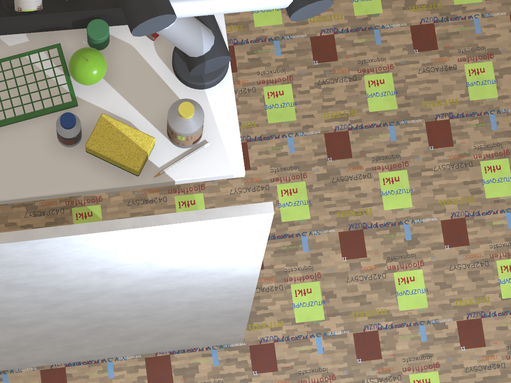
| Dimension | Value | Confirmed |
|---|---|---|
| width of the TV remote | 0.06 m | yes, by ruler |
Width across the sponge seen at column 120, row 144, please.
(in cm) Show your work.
Depth ≈ 425.0 cm
Opposite edges: (111, 163), (129, 125)
Size in the image = √((129 − 111)² + (163 − 125)²) = 42 px
Focal length ≈ 2230 px
True size = depth × size in the image / focal length = 425.0 × 42 / 2230 = 8.0 cm
